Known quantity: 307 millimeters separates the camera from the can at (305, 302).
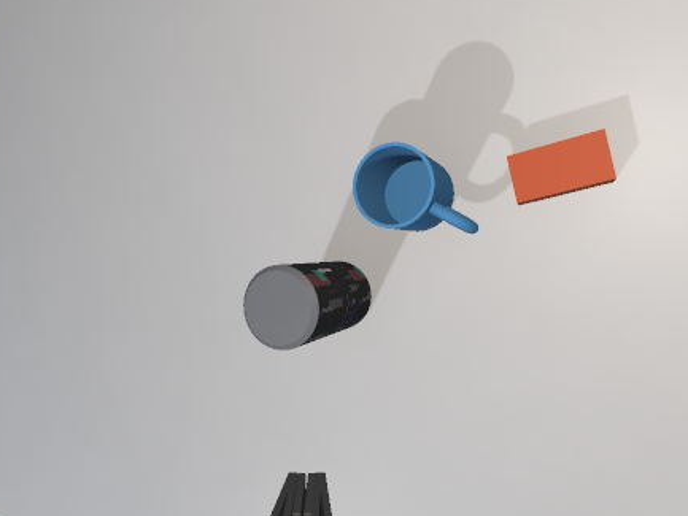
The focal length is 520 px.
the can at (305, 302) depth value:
307 millimeters
